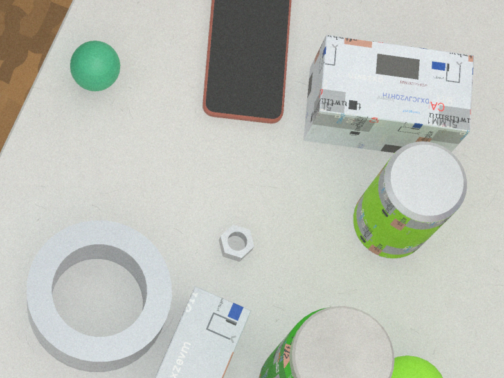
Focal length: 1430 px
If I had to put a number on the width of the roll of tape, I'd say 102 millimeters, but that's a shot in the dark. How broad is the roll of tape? 115 millimeters
